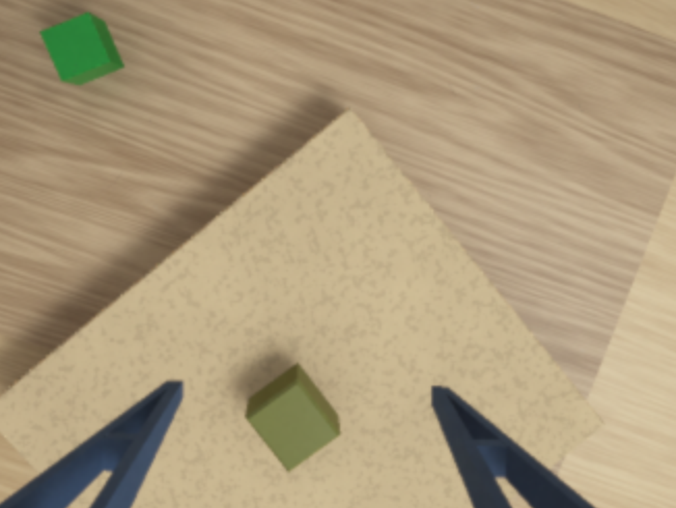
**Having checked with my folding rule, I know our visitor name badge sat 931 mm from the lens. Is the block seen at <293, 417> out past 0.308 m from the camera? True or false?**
False

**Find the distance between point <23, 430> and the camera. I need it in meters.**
0.262 m

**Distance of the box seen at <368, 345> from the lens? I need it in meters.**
0.264 m

